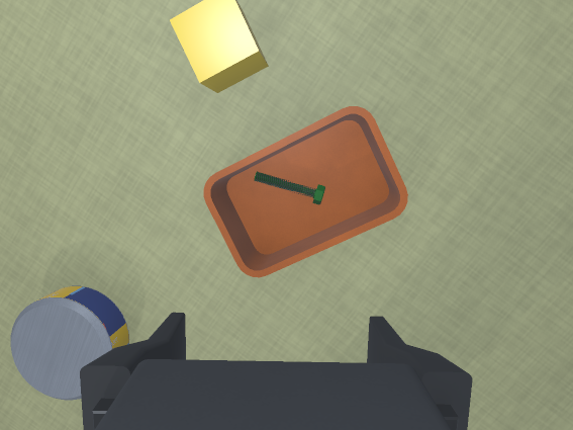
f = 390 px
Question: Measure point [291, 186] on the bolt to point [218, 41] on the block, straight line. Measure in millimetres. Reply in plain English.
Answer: They're about 107 mm apart.

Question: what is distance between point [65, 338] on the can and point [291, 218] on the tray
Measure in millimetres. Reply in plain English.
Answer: Roughly 196 mm.

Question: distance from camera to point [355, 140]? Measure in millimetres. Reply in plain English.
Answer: Looks like 283 mm.

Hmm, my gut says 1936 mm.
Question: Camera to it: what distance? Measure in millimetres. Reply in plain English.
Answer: The depth is 283 mm.

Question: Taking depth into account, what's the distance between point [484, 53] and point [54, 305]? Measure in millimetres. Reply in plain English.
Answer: roughly 360 mm

